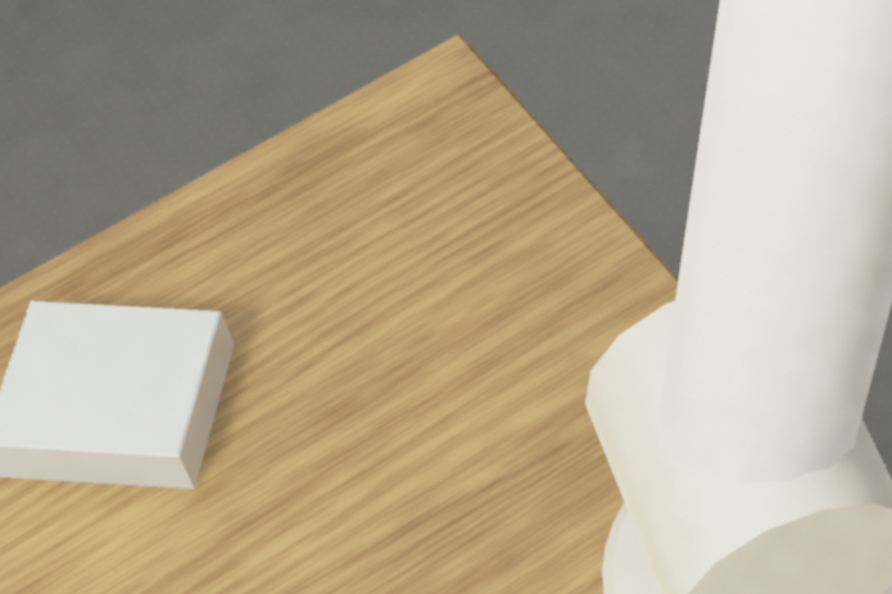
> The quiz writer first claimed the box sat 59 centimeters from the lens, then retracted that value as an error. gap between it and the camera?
Approximately 81.5 centimeters.
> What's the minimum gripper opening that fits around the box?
That'd be about 7.6 centimeters.
